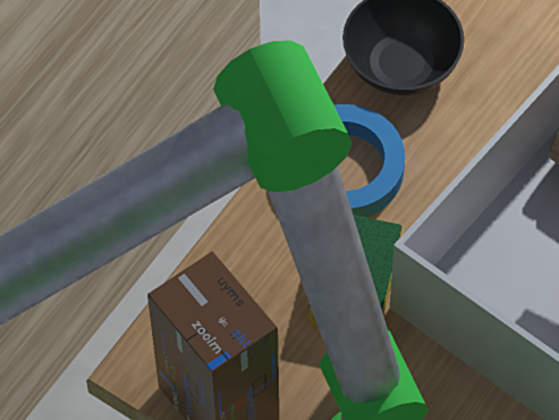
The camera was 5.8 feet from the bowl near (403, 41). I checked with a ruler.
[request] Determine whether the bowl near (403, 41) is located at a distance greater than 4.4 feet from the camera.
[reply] yes
